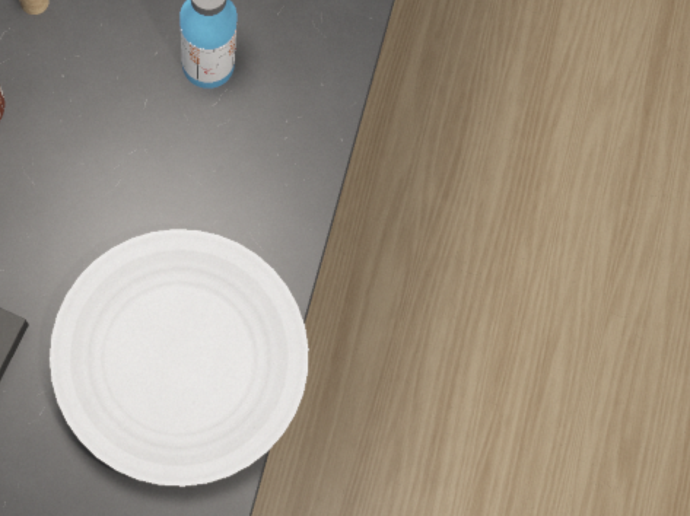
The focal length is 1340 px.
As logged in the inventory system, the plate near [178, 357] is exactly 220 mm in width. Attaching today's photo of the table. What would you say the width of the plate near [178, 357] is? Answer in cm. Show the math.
Actual span ≈ 22.0 cm, as given
So the width is 22.0 cm.
